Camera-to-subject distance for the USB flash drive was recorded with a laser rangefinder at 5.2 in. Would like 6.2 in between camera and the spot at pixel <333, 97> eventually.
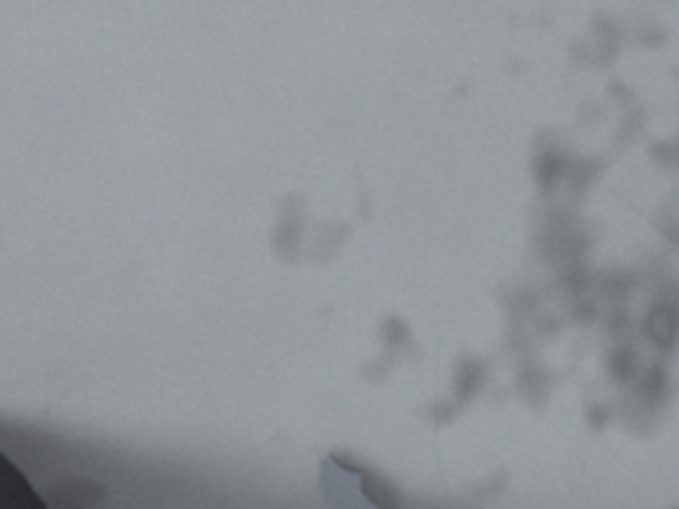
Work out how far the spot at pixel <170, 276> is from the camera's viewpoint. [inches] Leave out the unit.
7.1
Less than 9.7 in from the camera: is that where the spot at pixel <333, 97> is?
yes
